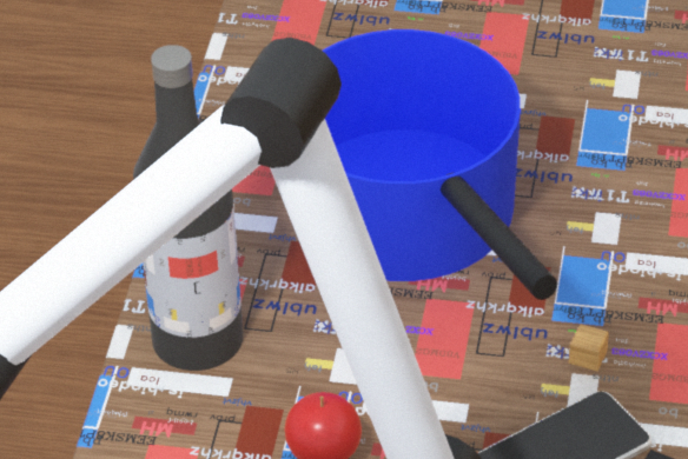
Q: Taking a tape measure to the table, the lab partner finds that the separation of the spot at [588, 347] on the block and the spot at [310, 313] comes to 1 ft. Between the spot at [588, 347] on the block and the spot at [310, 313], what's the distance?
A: Straight line: 1 ft.
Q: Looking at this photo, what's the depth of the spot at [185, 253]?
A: The camera is 8.2 ft from the spot at [185, 253].
